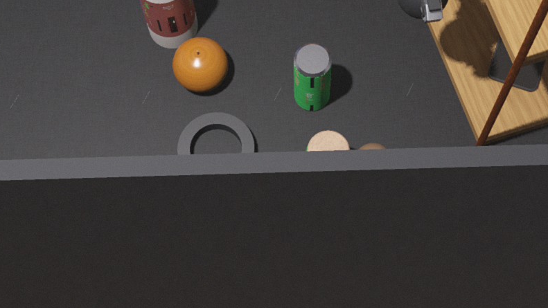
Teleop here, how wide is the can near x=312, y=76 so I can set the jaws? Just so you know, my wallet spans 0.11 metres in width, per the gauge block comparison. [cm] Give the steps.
Depth: about 144.2 cm
Opposite edges: (294, 76), (330, 76)
Size in pixels = 330 - 294 = 36 px
Focal length: about 1030 px
Physical size = depth * size in pixels / focal length = 144.2 * 36 / 1030 = 5.0 cm
